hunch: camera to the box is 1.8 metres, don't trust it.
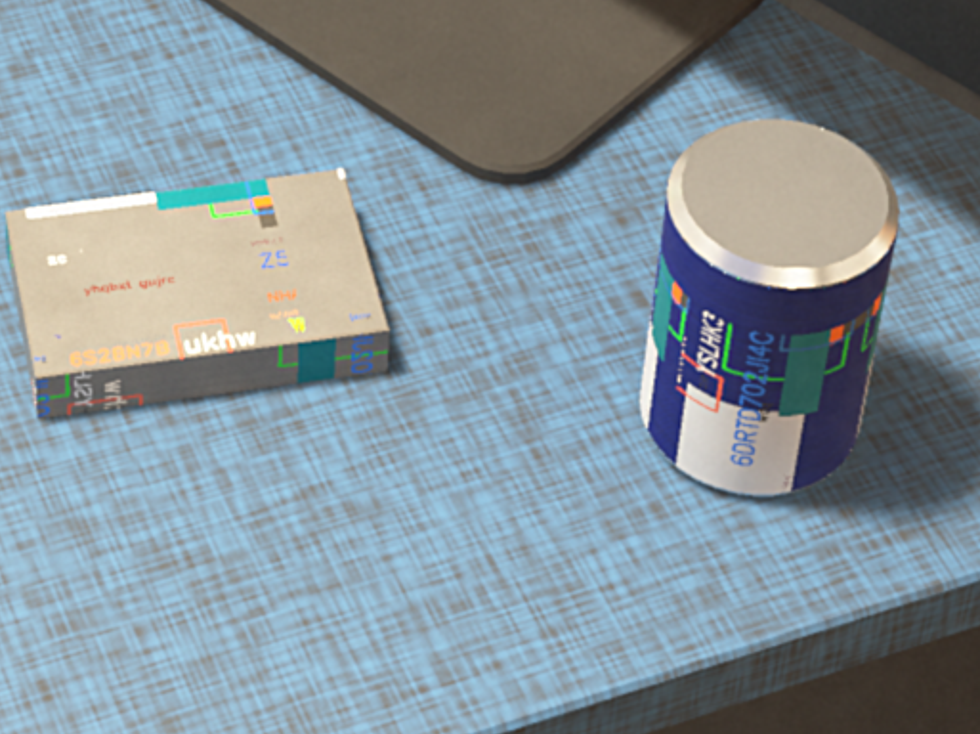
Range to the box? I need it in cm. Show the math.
Real size ≈ 12.1 cm
Endpoints: (19, 315), (369, 267)
Size in the image = √((369 − 19)² + (315 − 267)²) = 353 px
Focal length ≈ 3540 px
Distance from the camera = focal length × real size / size in the image = 3540 × 12.1 / 353 = 121.3 cm
